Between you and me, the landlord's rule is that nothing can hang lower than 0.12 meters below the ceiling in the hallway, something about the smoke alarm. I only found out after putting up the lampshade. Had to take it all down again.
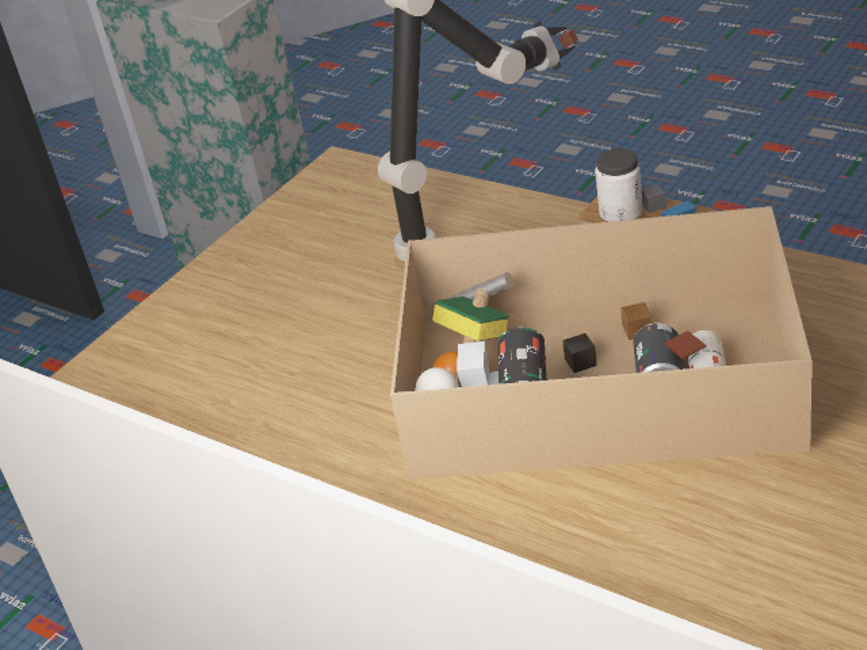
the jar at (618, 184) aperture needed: 0.07 meters
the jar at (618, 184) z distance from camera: 2.37 meters
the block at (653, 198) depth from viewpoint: 2.42 meters
